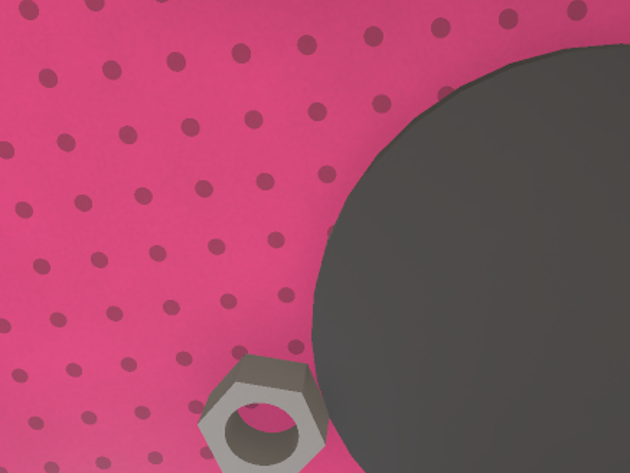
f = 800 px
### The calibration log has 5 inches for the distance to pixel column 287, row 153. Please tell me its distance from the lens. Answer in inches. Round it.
5 inches.

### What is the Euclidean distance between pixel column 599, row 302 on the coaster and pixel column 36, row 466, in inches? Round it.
Roughly 4 inches.

